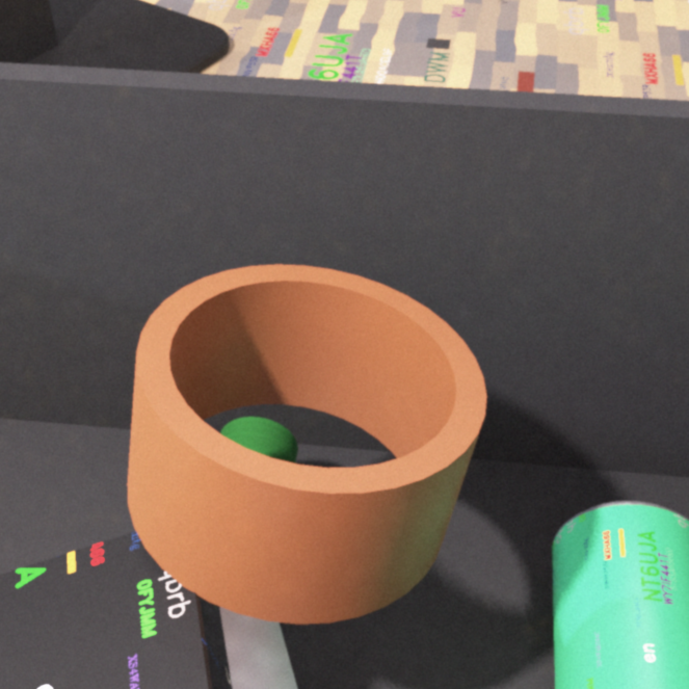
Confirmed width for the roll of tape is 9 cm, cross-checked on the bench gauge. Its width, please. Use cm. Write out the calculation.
Real span ≈ 9.0 cm (given)
Answer: 9.0 cm
